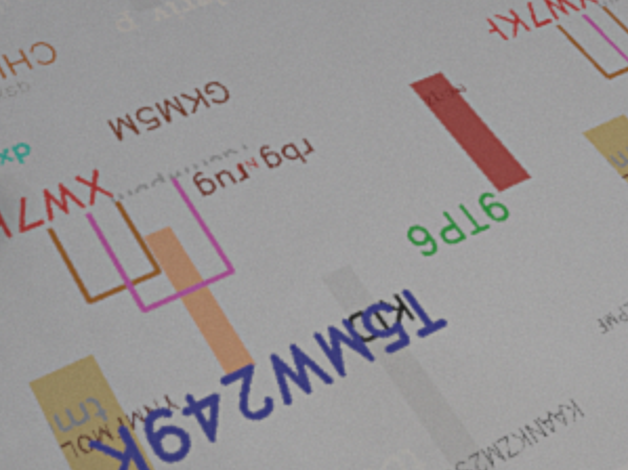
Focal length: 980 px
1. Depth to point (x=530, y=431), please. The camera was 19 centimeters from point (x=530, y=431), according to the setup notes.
19 centimeters
